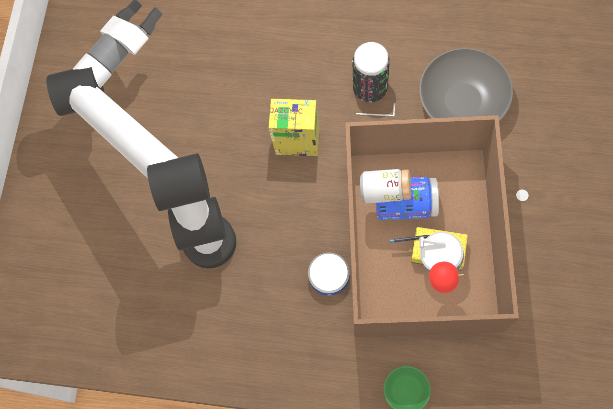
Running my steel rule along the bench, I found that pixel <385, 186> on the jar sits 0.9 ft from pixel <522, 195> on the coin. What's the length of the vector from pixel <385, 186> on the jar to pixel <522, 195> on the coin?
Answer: 0.9 ft.
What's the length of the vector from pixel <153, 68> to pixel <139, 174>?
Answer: Approx. 0.7 ft.
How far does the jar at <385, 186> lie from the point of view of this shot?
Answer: Approx. 4.5 ft.
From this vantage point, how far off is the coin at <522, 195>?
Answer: Approx. 4.9 ft.
